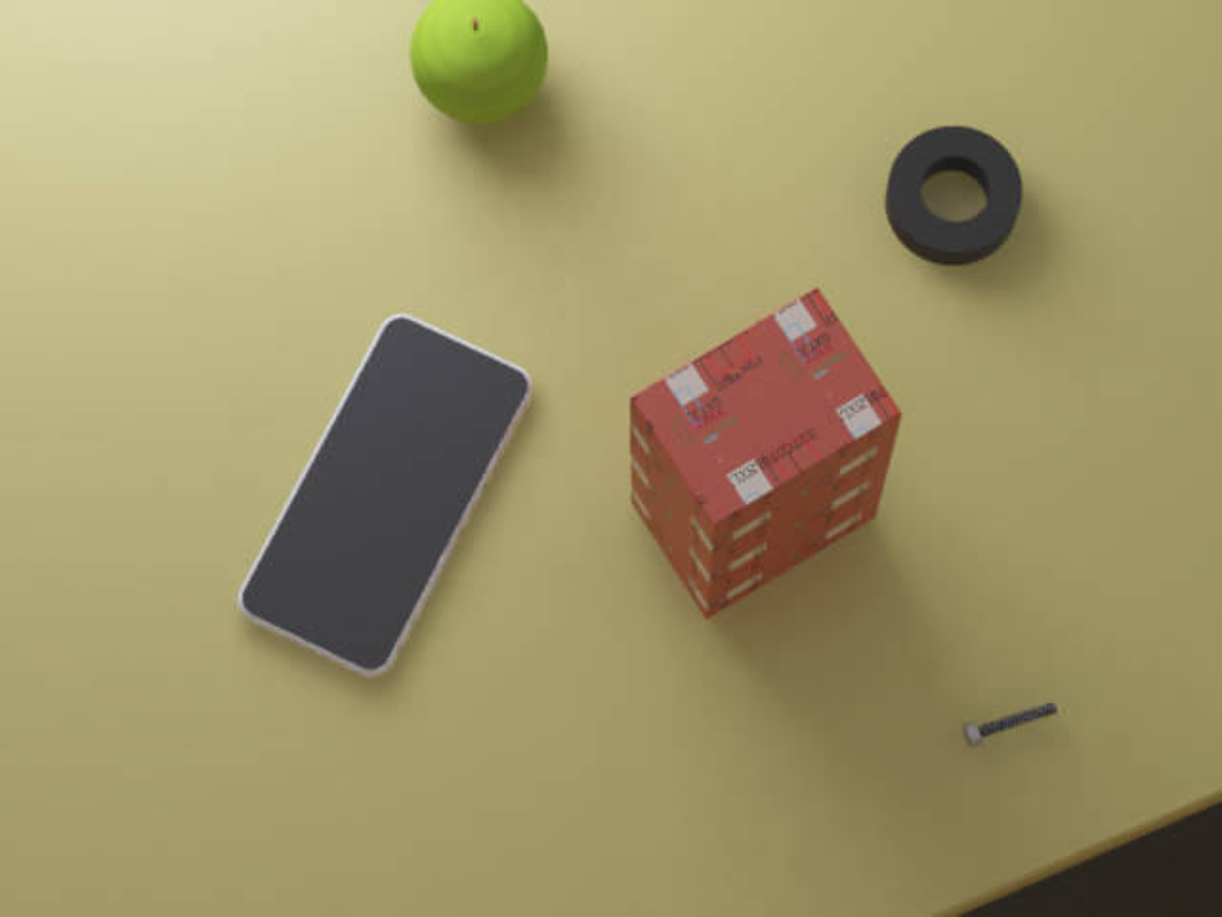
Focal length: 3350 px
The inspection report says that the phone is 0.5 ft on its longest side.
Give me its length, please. According to the information above, 0.5 ft.
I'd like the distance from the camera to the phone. That's 4.8 ft.
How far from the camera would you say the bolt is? That's 4.7 ft.
